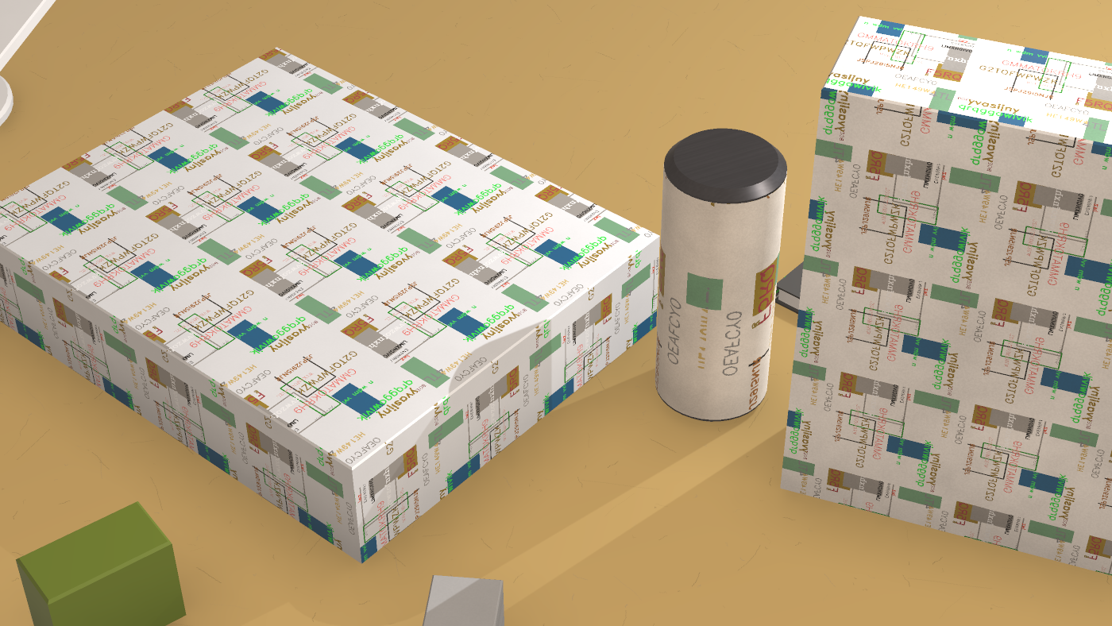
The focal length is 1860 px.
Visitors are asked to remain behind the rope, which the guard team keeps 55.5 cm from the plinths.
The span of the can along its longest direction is 13.9 cm.
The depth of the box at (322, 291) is 85 cm.
